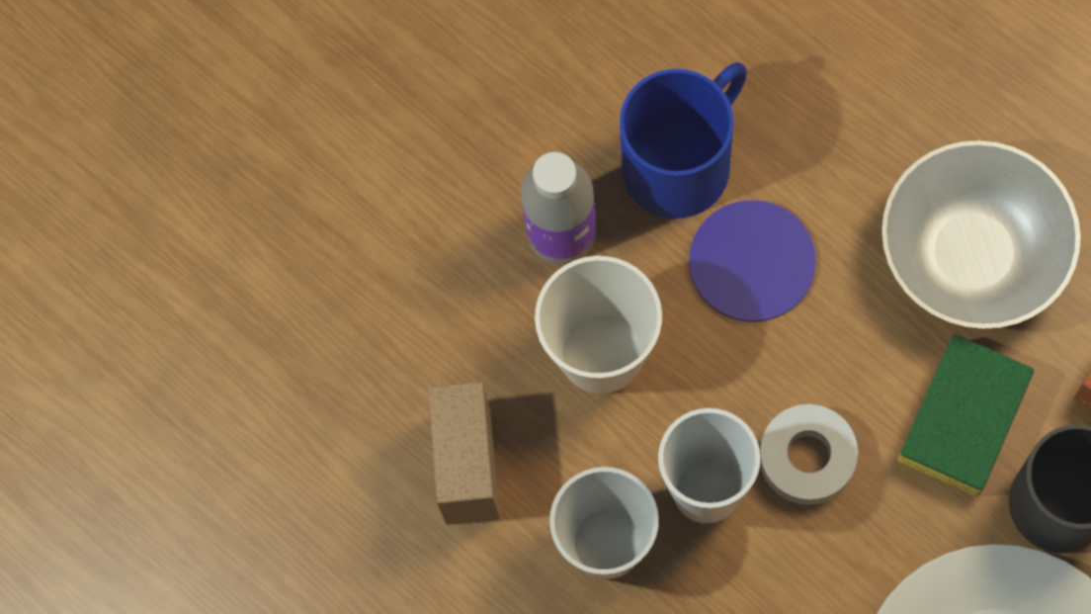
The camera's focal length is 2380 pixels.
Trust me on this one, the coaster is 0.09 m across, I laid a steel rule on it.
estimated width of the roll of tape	0.07 m.
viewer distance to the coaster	1.71 m.
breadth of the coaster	0.09 m.
